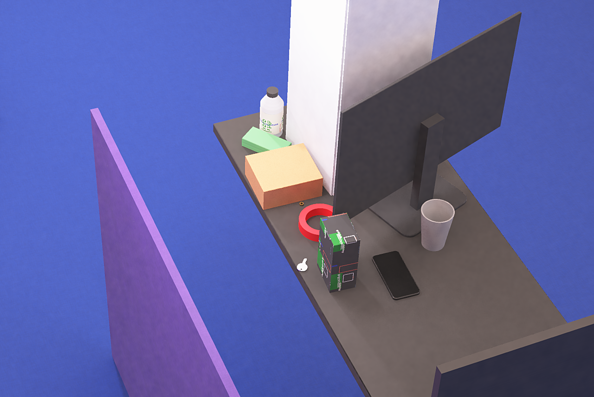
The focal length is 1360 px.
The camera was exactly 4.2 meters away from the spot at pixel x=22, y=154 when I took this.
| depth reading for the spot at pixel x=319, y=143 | 3.02 meters |
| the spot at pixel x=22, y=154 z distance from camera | 4.2 meters |
